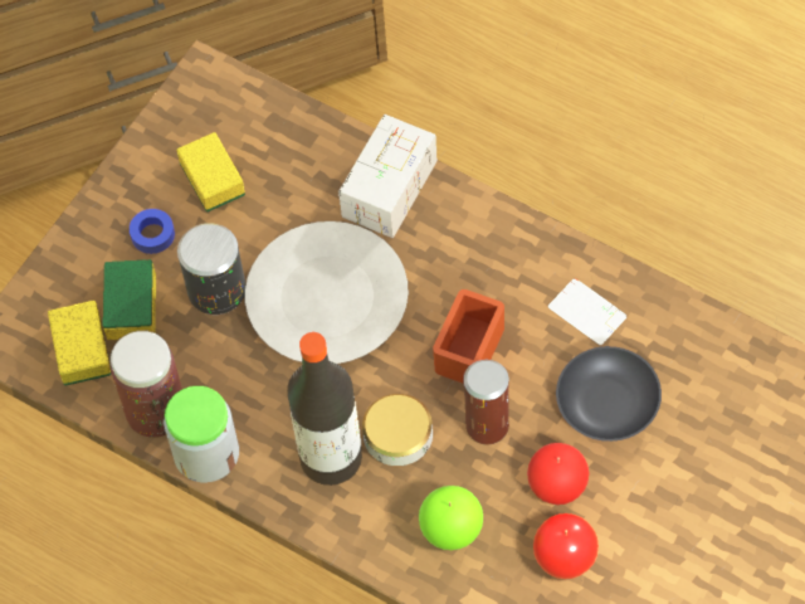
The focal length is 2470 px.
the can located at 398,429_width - 0.08 m
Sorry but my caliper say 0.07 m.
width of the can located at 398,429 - 0.07 m
